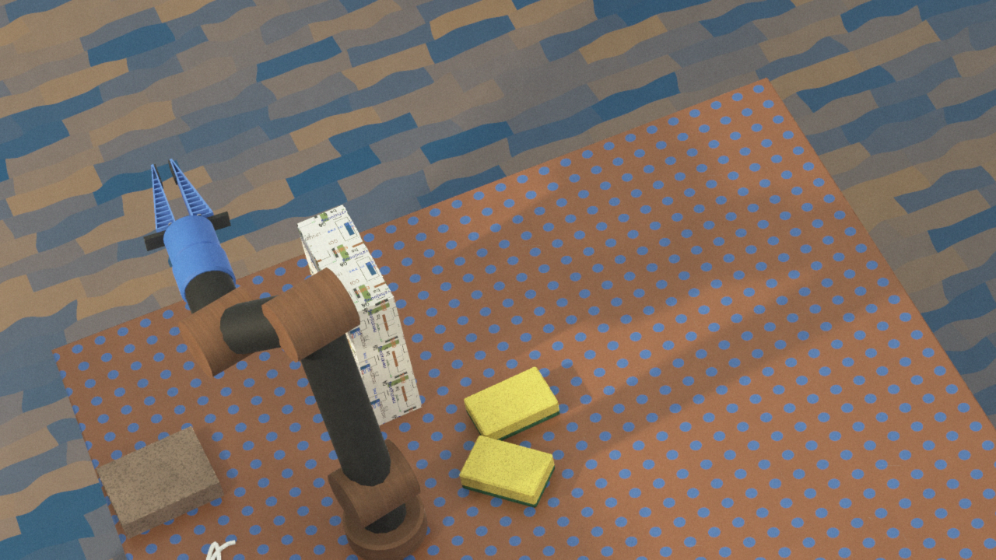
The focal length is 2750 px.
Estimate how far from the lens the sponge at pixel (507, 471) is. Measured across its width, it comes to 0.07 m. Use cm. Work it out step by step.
Real size ~ 7.0 cm (as stated)
Opposite edges: (499, 498), (514, 444)
Apparent size = sqrt((514 - 499)**2 + (498 - 444)**2) = 56 px
Depth = focal length * real size / apparent size = 2750 * 7.0 / 56 = 343.8 cm
